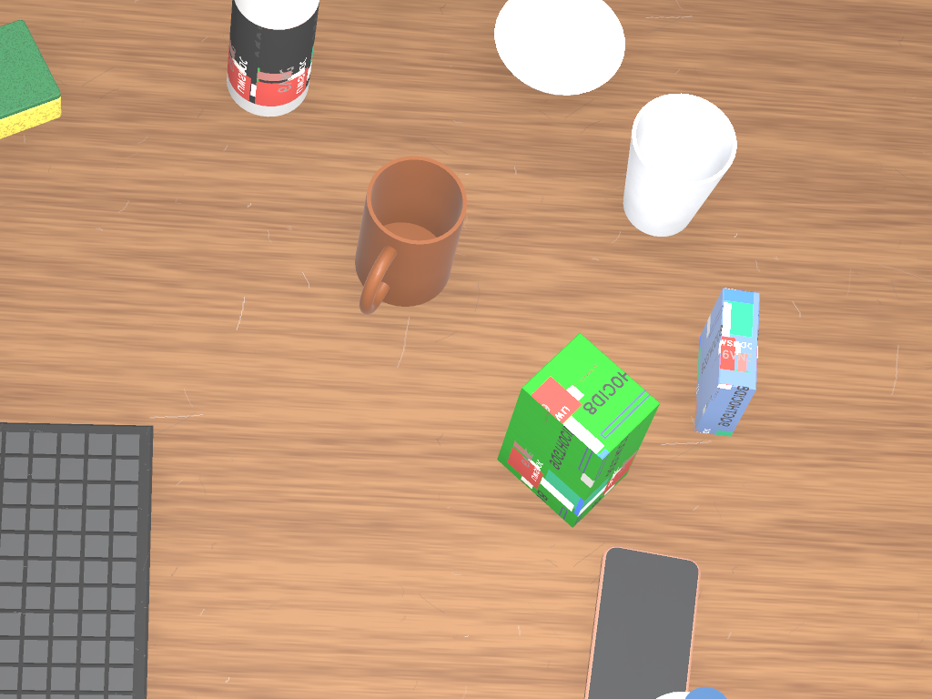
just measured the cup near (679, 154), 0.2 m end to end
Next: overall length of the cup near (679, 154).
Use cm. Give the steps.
Actual size: about 20.0 cm (given)
Answer: 20.0 cm
